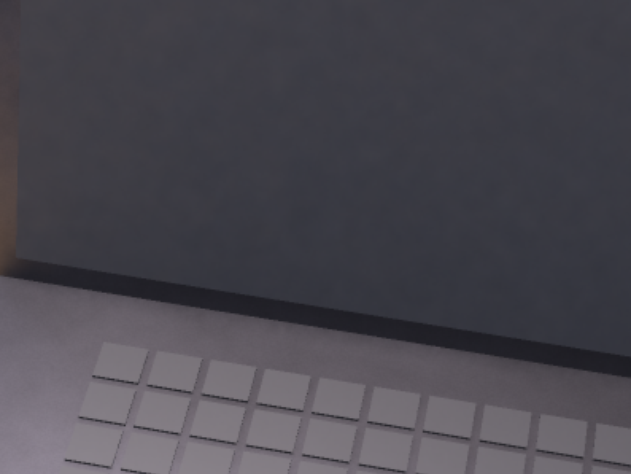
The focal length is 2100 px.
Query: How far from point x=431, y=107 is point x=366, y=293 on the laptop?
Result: roughly 7.6 cm
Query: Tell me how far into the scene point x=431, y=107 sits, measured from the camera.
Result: Roughly 68.9 cm from the viewpoint.
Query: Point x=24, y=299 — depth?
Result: Point x=24, y=299 sits about 74 cm away.
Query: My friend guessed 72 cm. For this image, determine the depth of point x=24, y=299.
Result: 74 cm, roughly.
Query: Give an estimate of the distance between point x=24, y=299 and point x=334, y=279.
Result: Approximately 11 cm.
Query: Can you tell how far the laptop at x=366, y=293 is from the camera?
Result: 72.7 cm or so.
